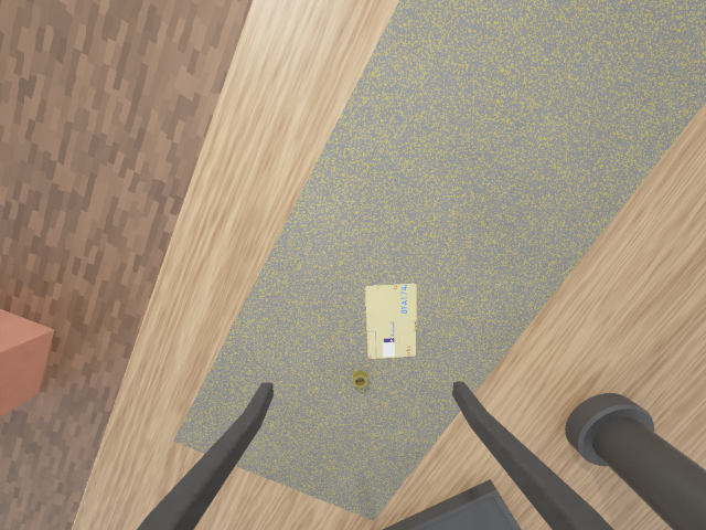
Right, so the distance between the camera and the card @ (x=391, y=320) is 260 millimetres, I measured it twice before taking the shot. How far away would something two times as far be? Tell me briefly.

It works out to 520 millimetres.

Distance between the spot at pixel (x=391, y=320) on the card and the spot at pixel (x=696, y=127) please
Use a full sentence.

The direct distance between the spot at pixel (x=391, y=320) on the card and the spot at pixel (x=696, y=127) works out to 335 millimetres.

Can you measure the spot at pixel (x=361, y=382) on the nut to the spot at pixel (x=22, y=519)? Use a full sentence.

The segment joining the spot at pixel (x=361, y=382) on the nut and the spot at pixel (x=22, y=519) has a length of 2336 millimetres.

